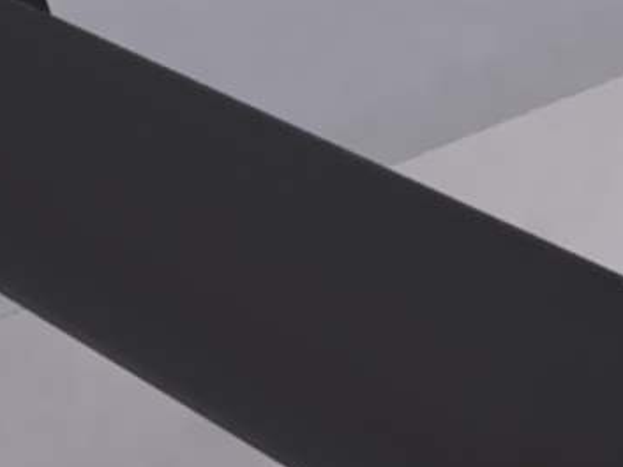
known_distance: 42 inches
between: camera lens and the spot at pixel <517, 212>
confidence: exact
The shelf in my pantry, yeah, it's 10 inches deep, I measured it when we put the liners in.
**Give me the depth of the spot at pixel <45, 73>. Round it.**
about 28 inches

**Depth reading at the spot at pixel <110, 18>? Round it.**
about 90 inches

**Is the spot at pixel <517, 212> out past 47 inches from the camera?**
nope

